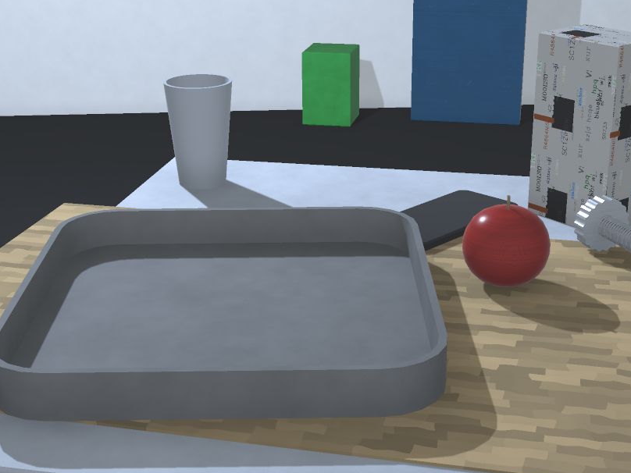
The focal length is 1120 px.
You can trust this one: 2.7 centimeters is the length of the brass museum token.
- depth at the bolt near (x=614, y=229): 95.3 centimeters
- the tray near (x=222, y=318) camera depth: 85.2 centimeters
